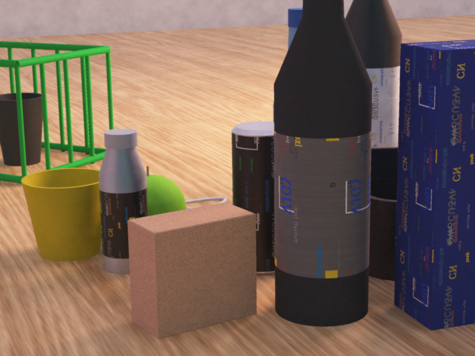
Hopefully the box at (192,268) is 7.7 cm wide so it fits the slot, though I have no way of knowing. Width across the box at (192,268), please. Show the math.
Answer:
Depth ≈ 75.4 cm
Edges: (130, 273), (256, 267)
Size in the image = √((256 - 130)² + (273 - 267)²) = 126 px
Focal length ≈ 950 px
Physical size = depth · size in the image / focal length = 75.4 · 126 / 950 = 10.0 cm
